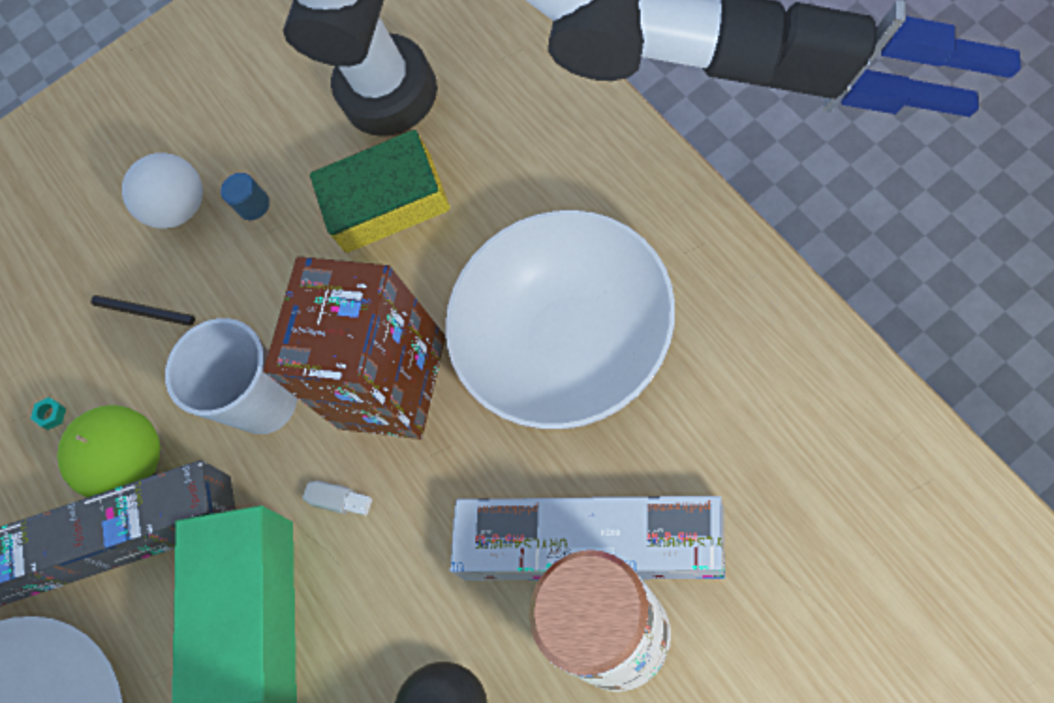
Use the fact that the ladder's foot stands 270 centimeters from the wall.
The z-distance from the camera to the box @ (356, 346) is 72.8 centimeters.
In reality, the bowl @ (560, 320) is 15.4 centimeters wide.
